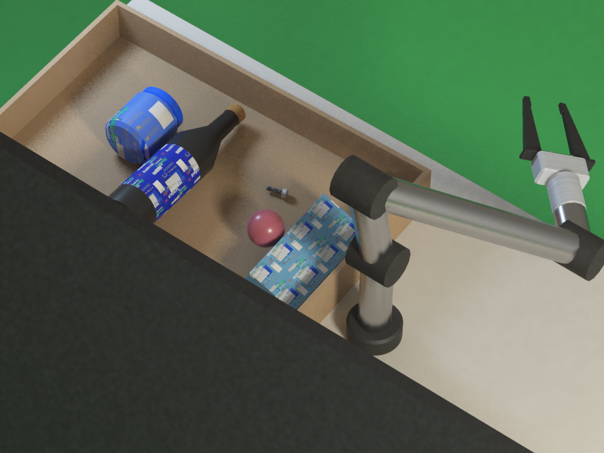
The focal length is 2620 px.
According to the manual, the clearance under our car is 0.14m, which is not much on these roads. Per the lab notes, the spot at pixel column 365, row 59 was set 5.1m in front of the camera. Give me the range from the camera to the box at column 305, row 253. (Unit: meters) 3.84m
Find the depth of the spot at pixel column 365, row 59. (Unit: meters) 5.1m
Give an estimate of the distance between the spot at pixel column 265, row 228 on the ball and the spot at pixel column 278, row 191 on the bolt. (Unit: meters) 0.14m
